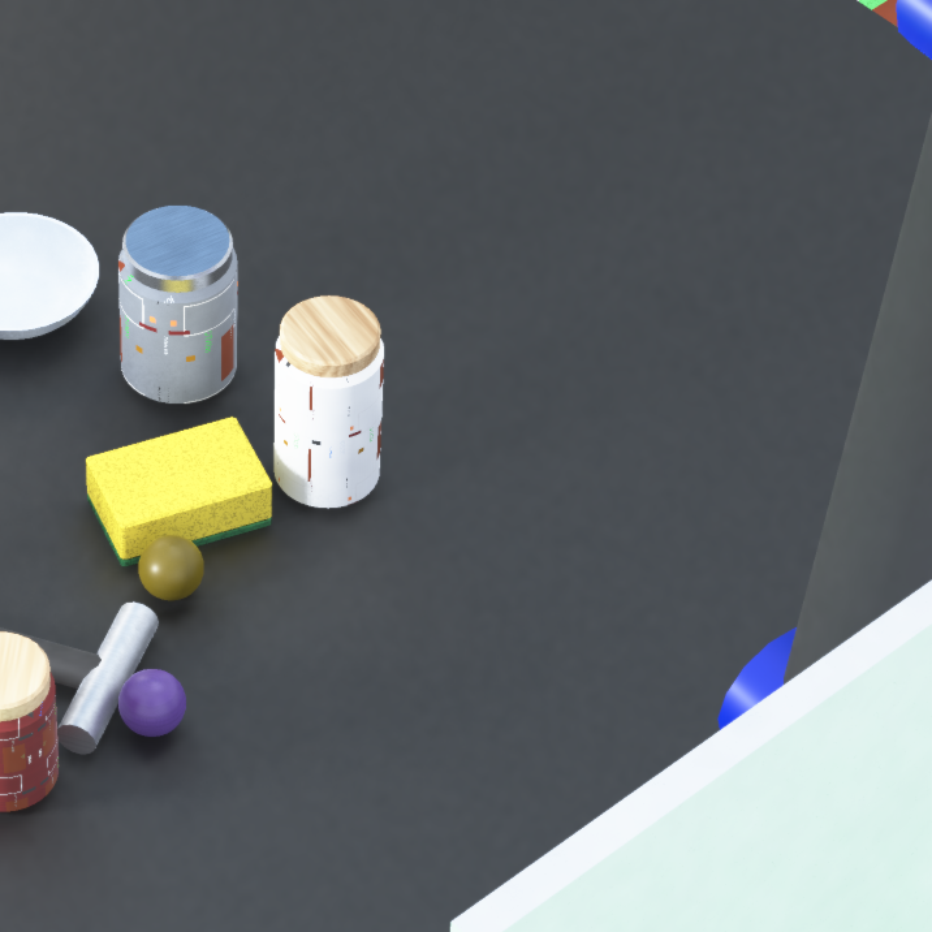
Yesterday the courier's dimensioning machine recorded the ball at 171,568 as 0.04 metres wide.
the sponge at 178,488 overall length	0.11 metres
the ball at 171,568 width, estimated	0.04 metres
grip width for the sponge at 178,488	0.07 metres
